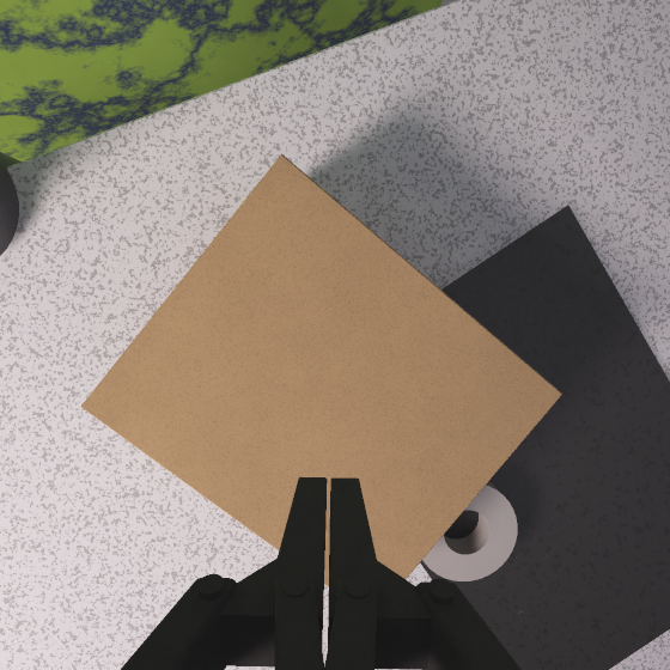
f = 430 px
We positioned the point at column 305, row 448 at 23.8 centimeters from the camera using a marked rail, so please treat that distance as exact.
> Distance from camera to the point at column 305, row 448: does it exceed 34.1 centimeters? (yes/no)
No.
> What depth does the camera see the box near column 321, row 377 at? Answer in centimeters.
The camera is 23.5 centimeters from the box near column 321, row 377.
